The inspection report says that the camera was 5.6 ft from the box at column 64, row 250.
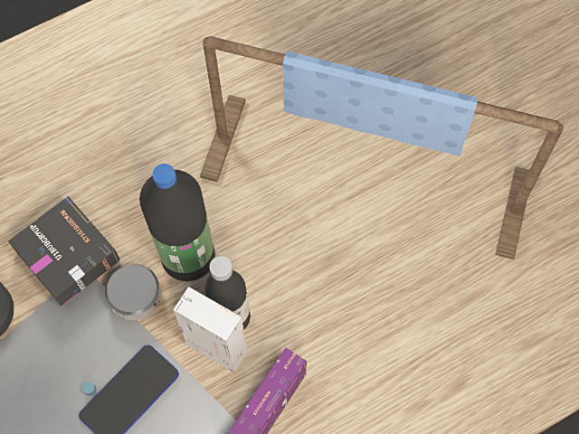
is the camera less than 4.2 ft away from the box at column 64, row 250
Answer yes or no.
No

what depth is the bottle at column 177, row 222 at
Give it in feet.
4.9 ft

